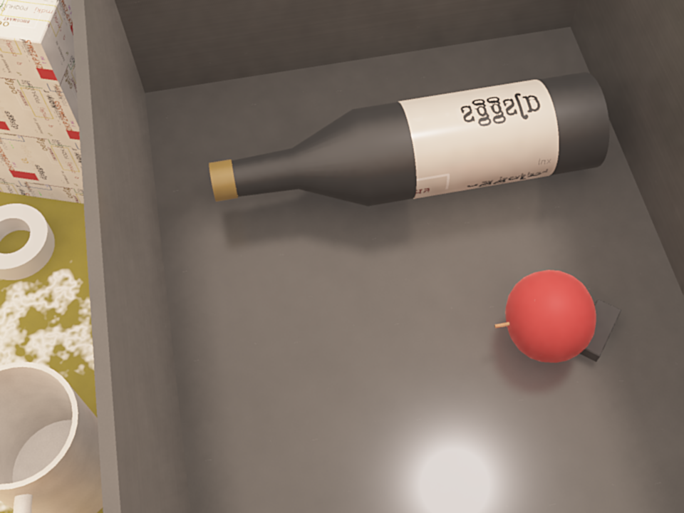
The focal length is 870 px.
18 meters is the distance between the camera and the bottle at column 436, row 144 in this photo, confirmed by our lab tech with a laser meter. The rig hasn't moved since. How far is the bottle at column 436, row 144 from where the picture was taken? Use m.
I think there's been a mix-up: it looks like 0.64 meters, not 18 meters.
